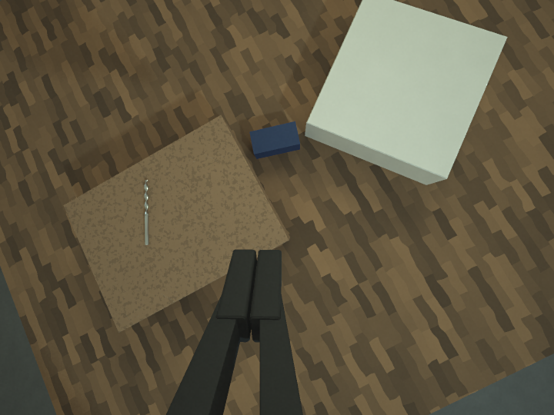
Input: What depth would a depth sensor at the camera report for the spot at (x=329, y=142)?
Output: 25.4 cm
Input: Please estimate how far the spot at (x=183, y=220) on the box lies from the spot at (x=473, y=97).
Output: 31 cm
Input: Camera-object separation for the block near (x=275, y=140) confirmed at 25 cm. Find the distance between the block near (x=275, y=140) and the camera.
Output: 25 cm
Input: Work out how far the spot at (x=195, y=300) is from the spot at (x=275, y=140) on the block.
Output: 20.8 cm
